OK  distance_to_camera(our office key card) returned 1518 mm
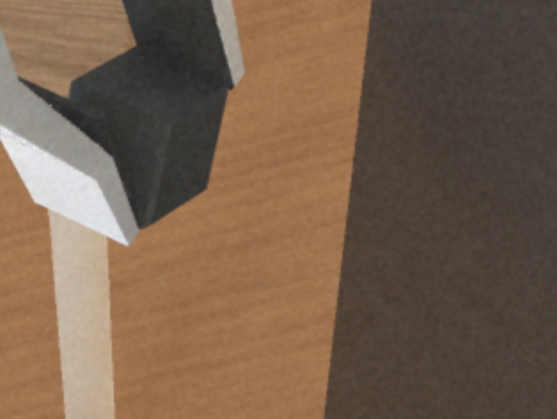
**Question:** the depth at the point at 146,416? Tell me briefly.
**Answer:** Relative to the camera, the point at 146,416 sits at a depth of 1701 mm.

